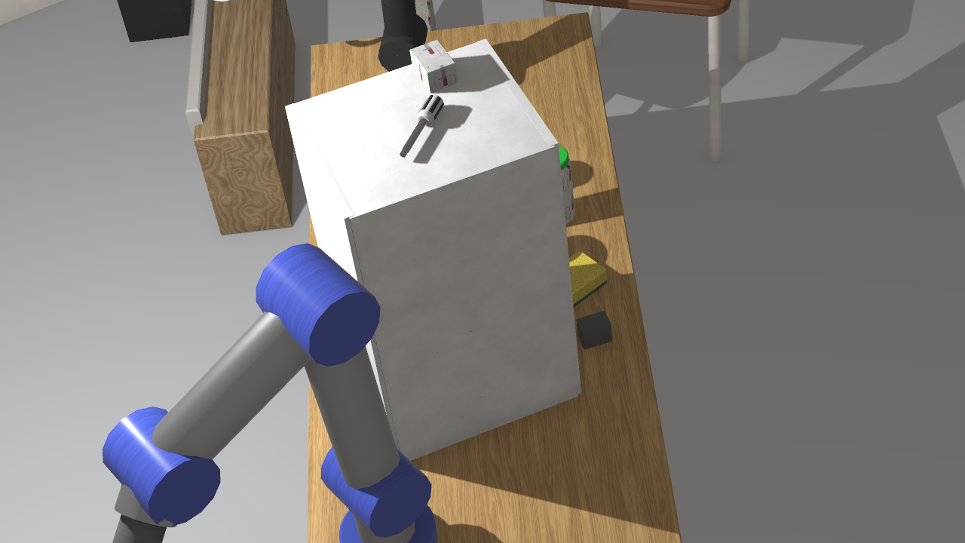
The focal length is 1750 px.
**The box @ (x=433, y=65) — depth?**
2.45 m

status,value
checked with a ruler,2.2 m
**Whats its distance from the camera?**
2.2 m

